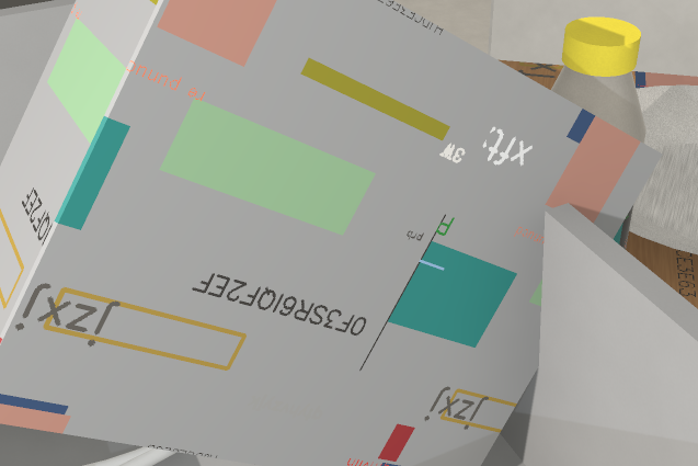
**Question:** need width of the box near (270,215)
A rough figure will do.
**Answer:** About 0.19 m

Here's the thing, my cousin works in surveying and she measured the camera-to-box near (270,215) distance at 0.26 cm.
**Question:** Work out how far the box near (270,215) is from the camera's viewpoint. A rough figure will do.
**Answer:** 0.26 cm can't be right. It looks like about 0.26 m.

